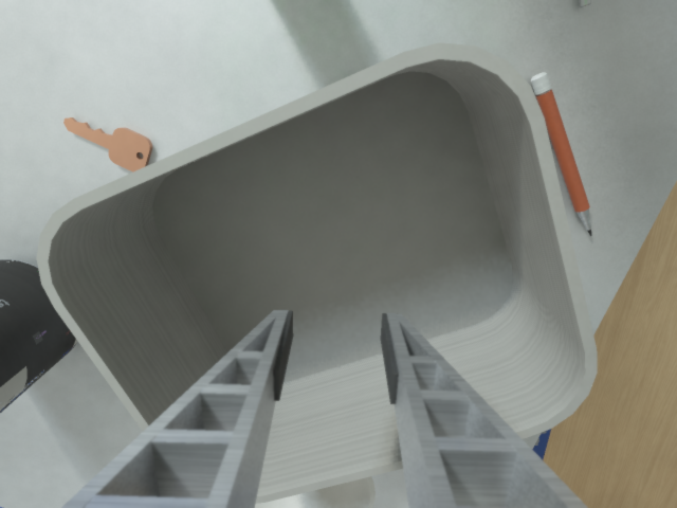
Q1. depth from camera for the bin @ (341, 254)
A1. 24.2 cm

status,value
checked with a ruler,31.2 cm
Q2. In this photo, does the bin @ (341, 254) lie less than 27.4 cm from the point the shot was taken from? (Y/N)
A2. N

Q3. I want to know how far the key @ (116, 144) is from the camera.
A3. 29.1 cm

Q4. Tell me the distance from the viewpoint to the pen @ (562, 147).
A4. 27 cm

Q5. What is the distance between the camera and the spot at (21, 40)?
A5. 27.4 cm

